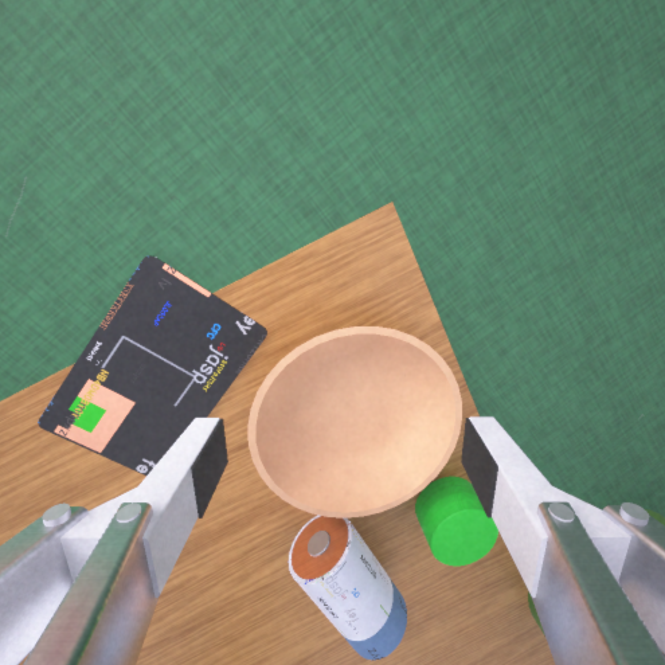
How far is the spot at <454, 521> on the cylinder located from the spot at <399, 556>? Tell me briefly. Just about 5.2 cm.
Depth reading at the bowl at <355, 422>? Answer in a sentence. The bowl at <355, 422> sits about 16.3 cm away.
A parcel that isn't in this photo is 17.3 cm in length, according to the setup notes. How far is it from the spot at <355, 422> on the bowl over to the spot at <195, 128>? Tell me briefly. Roughly 13.2 cm in a straight line.
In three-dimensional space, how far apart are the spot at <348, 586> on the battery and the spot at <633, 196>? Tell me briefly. Roughly 20.9 cm in a straight line.
